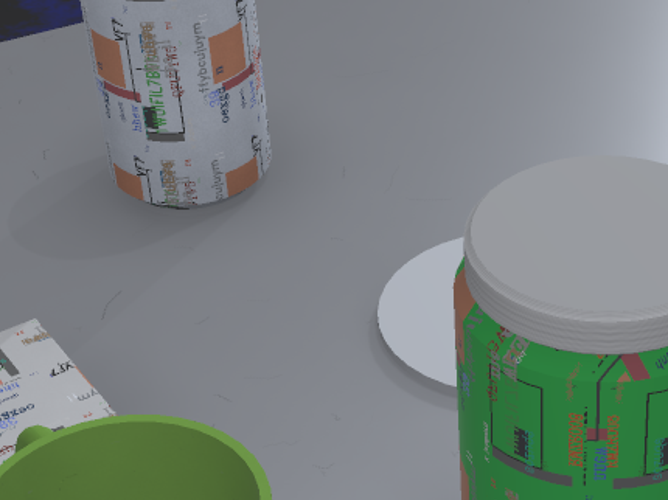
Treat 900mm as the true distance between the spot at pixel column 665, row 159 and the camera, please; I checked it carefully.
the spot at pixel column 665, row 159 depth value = 900mm
